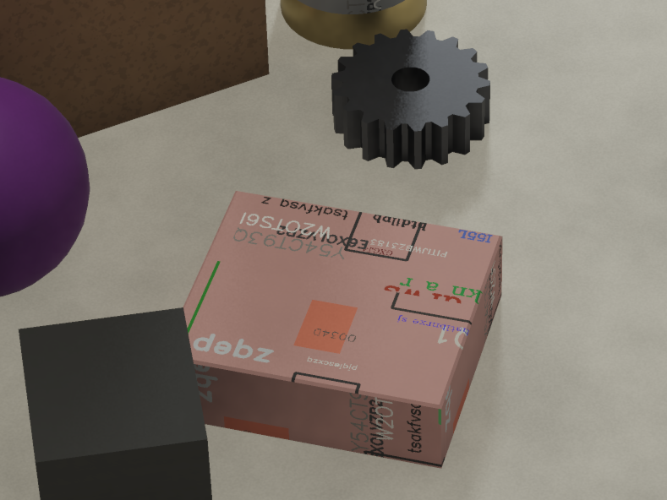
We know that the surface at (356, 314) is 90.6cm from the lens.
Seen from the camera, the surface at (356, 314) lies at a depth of 90.6cm.
